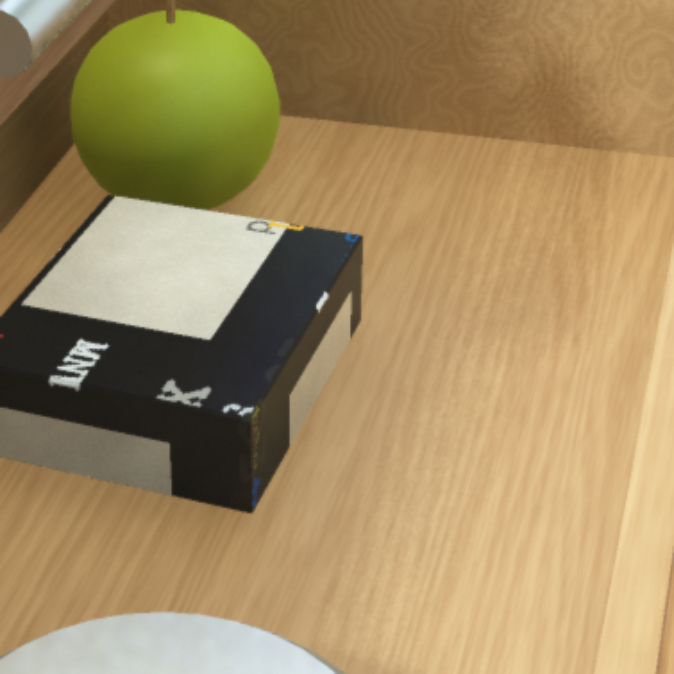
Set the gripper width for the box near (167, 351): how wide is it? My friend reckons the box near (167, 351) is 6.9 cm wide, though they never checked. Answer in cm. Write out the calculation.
Distance from the camera ≈ 40.5 cm
Edges: (8, 307), (326, 379)
Apparent span = sqrt((326 - 8)^2 + (379 - 307)^2) = 326 px
Focal length ≈ 1660 px
True span = distance from the camera * apparent span / focal length = 40.5 * 326 / 1660 = 8.0 cm
